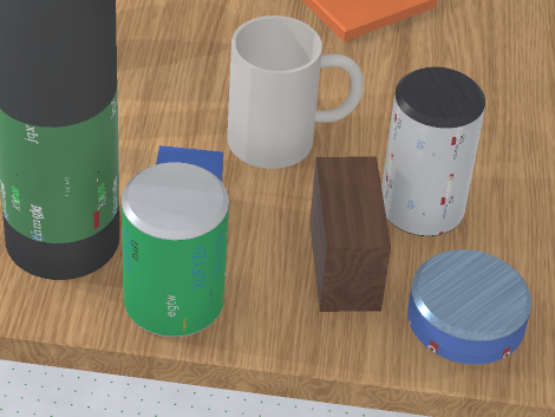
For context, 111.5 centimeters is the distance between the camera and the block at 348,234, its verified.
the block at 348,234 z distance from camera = 111.5 centimeters.
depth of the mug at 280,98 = 121.7 centimeters.
